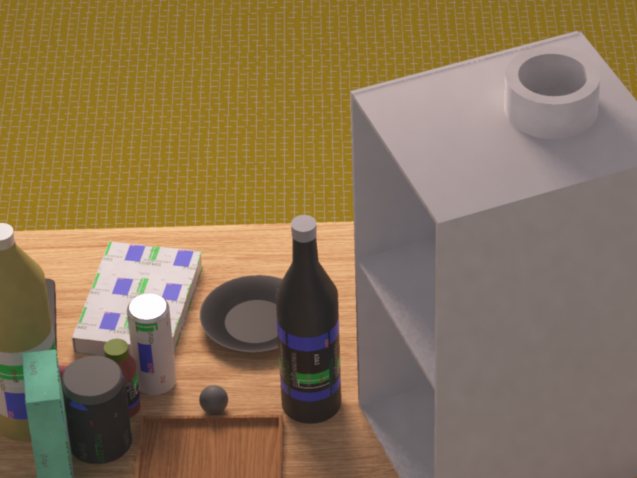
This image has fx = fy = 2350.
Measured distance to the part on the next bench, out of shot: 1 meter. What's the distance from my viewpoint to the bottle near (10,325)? ~2.8 meters
